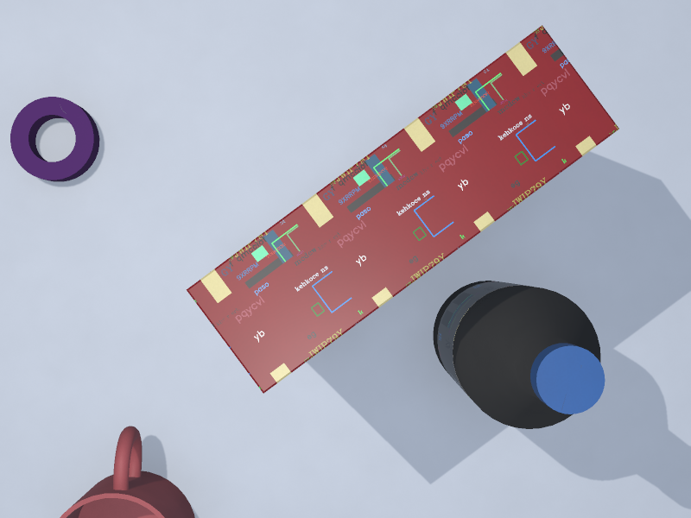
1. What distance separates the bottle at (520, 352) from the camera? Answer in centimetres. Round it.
~57 cm
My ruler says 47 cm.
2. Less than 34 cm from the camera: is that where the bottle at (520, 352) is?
No
